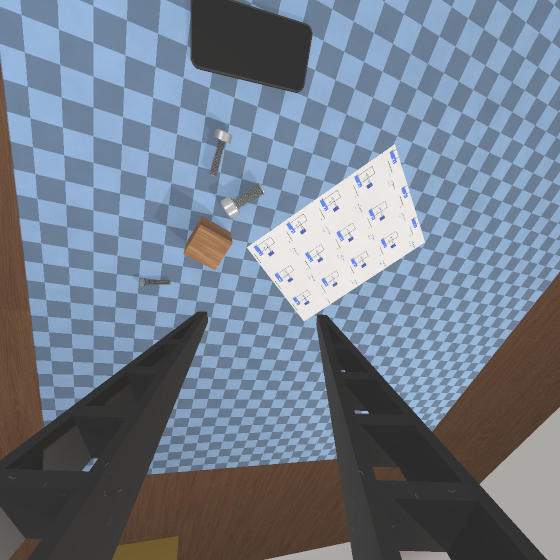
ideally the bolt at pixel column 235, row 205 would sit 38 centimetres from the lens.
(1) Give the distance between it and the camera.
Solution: about 38.7 centimetres
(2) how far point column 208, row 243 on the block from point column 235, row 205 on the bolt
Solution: about 7 centimetres
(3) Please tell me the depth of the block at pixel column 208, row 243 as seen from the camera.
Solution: about 37.8 centimetres
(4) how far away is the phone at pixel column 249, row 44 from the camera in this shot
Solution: about 31.9 centimetres
